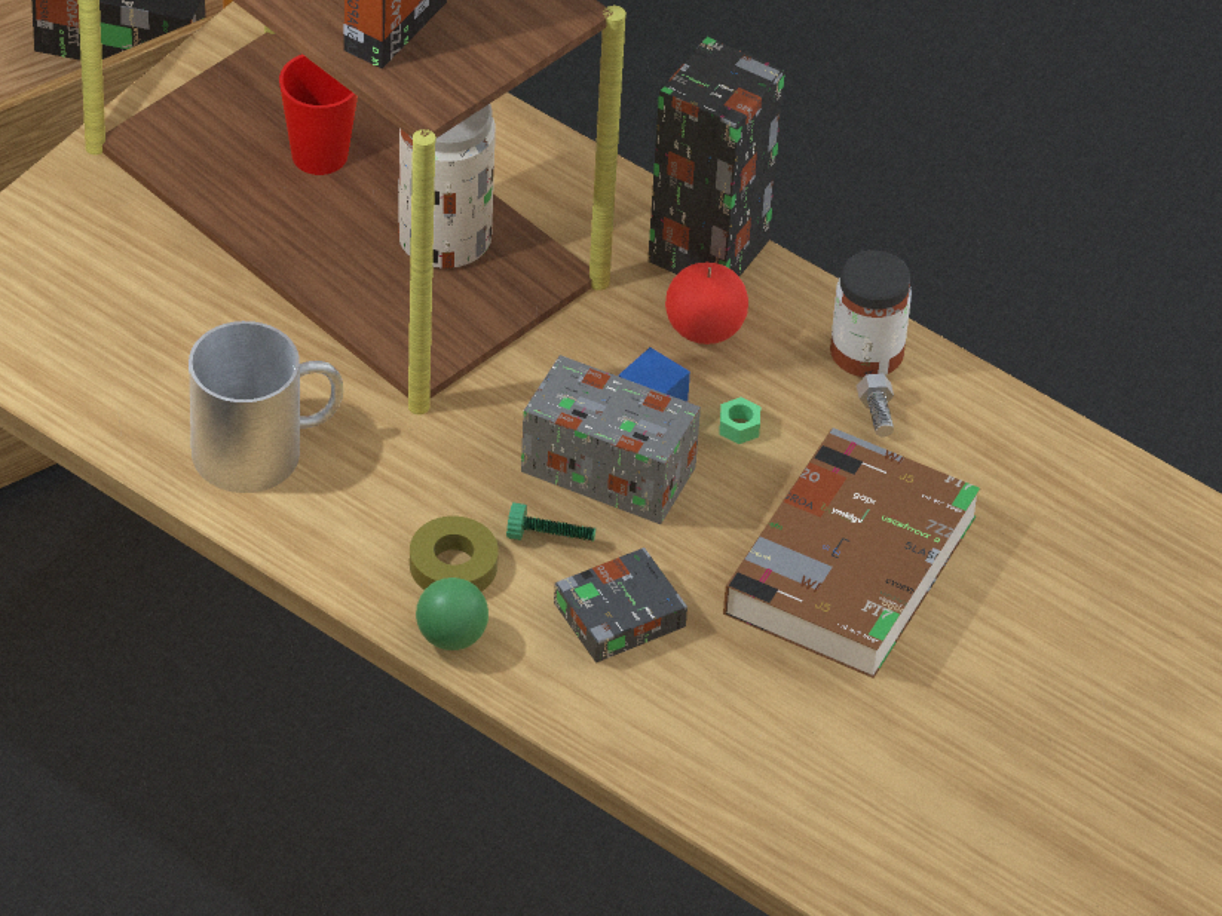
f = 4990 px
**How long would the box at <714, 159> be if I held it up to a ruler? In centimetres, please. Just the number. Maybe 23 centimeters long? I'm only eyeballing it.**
19

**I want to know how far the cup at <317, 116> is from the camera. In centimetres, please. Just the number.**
418

